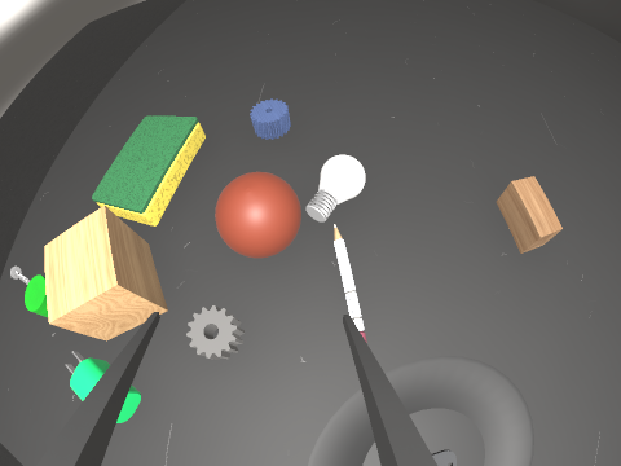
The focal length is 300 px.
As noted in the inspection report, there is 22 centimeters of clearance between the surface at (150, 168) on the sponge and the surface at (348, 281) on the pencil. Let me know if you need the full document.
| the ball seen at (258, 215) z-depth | 20 centimeters. |
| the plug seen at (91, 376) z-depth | 16.9 centimeters. |
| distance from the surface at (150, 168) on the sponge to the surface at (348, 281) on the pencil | 22 centimeters. |
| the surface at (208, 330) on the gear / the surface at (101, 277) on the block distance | 9.2 centimeters. |
